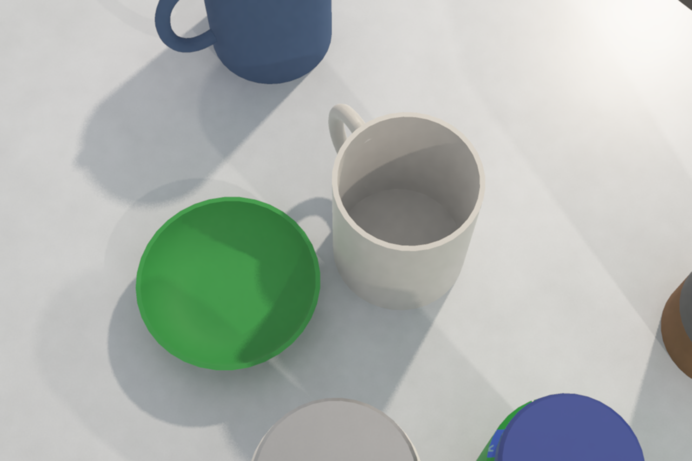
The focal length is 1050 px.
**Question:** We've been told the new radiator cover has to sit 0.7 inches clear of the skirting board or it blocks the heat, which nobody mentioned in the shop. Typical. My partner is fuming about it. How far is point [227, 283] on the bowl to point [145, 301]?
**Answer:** 2.2 inches

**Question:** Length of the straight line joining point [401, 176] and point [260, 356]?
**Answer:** 5.8 inches

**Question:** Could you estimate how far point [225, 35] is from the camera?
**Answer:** 27.3 inches

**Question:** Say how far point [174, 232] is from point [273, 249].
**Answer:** 2.5 inches

